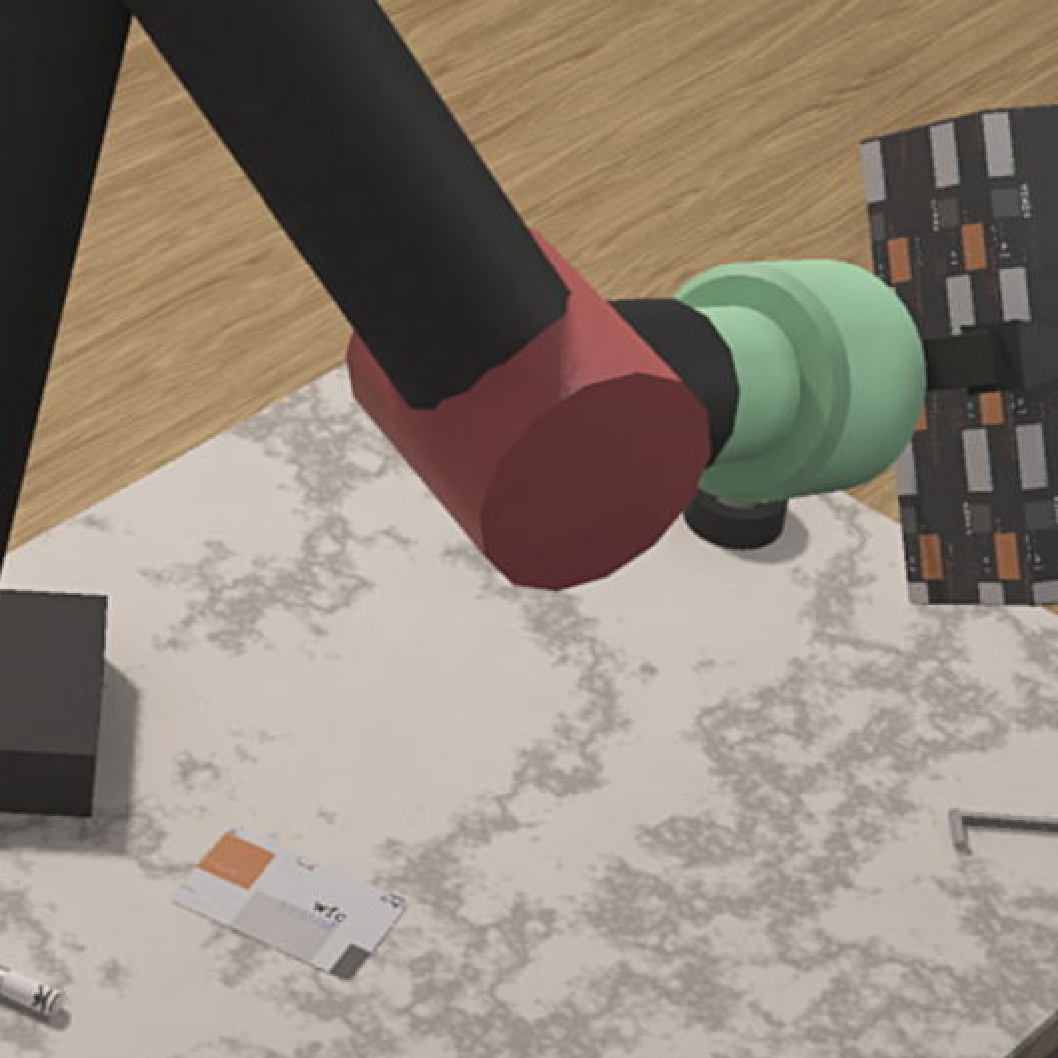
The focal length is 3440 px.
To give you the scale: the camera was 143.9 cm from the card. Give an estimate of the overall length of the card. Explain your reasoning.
Distance from the camera = 143.9 cm (as stated)
Edge pixels: (202, 862), (379, 942)
Apparent size = √((379 − 202)² + (942 − 862)²) = 194 px
Actual size = distance from the camera × apparent size ÷ focal length = 143.9 × 194 ÷ 3440 = 8.1 cm
